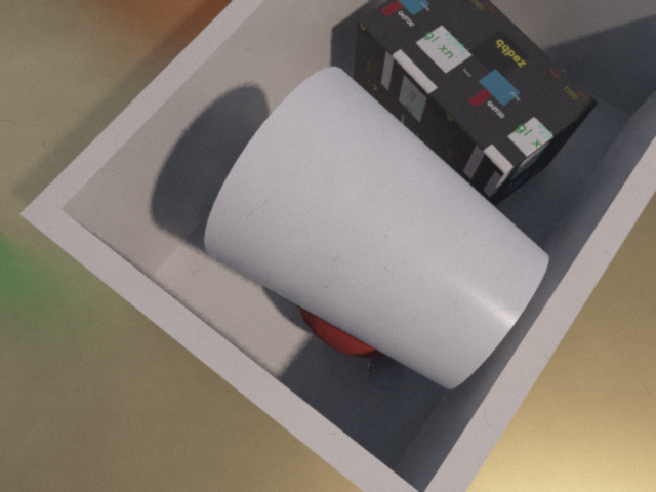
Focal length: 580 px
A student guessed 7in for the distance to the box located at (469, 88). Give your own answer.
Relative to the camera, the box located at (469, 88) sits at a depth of 12in.
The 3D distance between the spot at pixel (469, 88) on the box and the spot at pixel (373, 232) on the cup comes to 6in.
